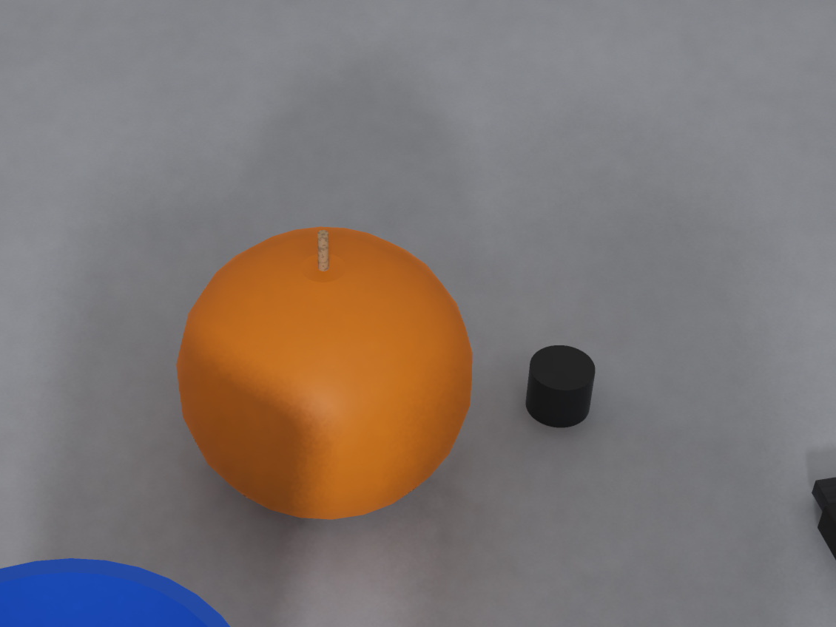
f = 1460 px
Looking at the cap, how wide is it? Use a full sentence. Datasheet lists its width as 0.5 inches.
The width across the cap works out to 0.5 inches.
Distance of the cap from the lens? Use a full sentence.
Measured from the camera, the cap is 11.2 inches away.
